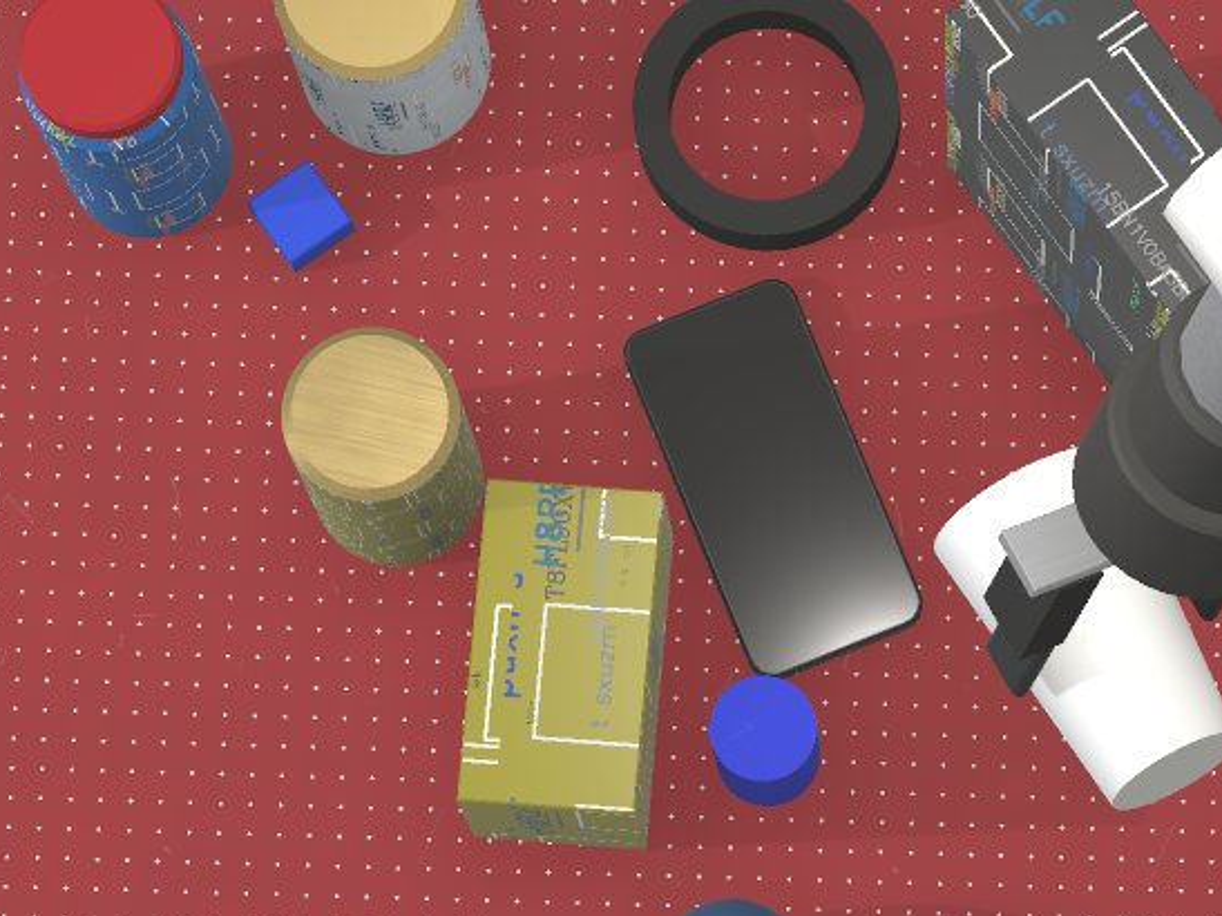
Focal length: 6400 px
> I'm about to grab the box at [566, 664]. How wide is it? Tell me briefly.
The box at [566, 664] measures 0.07m across.
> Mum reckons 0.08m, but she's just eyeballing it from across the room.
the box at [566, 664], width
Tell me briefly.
The width of the box at [566, 664] is 0.07m.
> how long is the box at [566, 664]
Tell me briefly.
The span of the box at [566, 664] along its longest direction is 0.14m.
